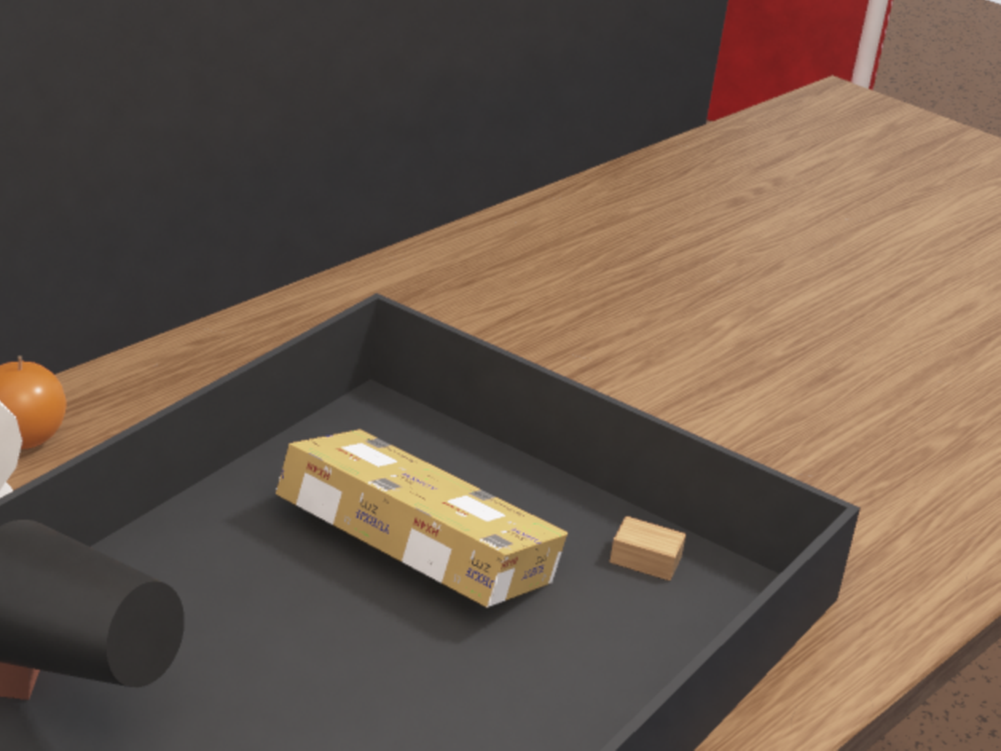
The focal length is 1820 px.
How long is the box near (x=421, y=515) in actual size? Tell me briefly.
Around 19.3 cm long.
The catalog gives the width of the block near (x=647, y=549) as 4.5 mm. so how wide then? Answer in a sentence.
Roughly 4.5 cm. The 4.5 mm figure must have the wrong number or unit.
